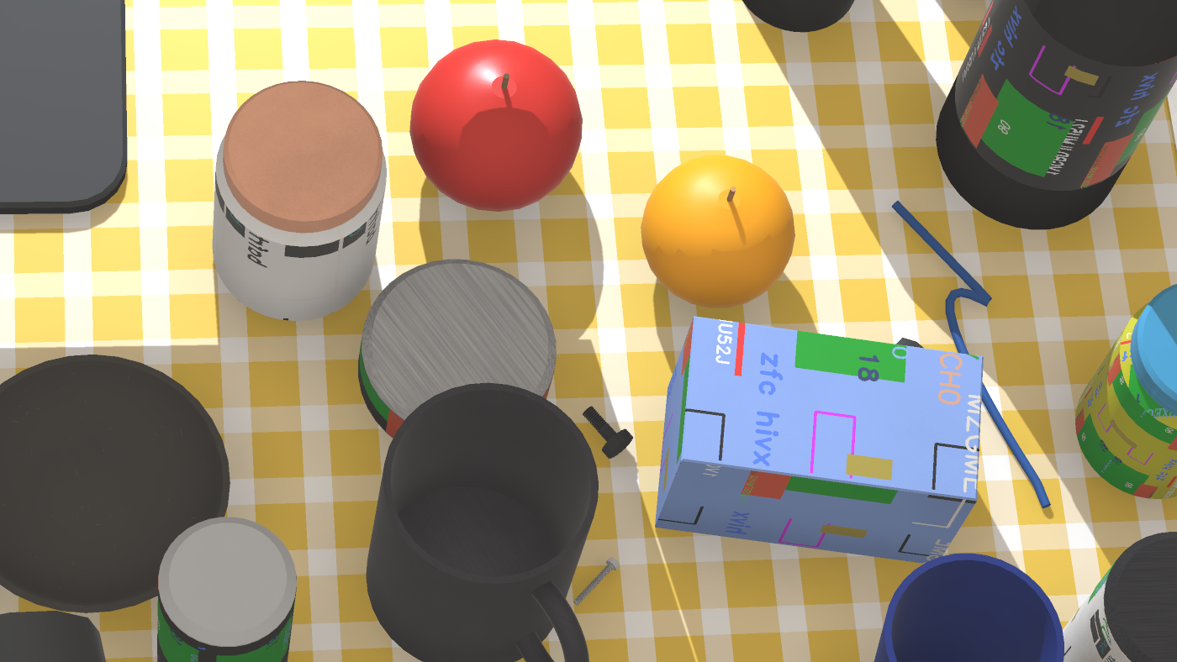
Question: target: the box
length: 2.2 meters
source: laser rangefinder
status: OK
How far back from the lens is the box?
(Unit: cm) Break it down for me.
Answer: 2.2 meters can't be right, so I'll go by the picture.
Actual span ≈ 14.0 cm
Edge pixels: (664, 420), (978, 462)
Span in pixels = √((978 - 664)² + (462 - 420)²) = 317 px
Focal length ≈ 3250 px
Distance from the camera = focal length × actual span / span in pixels = 3250 × 14.0 / 317 = 143.5 cm
